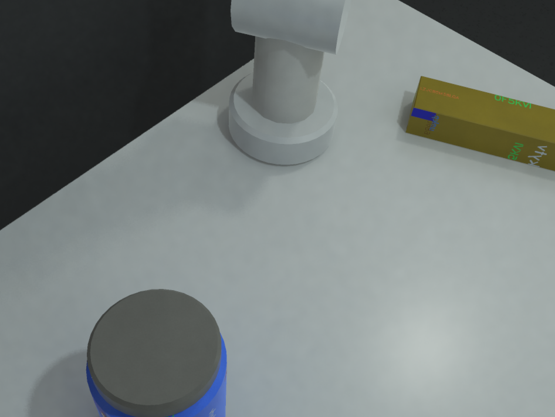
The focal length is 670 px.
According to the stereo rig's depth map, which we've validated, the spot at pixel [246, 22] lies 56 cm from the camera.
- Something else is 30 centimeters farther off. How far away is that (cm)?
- 86 centimeters.
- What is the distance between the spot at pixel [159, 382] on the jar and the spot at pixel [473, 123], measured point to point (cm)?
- About 43.9 centimeters.
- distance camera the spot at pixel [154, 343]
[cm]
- About 39.5 centimeters.
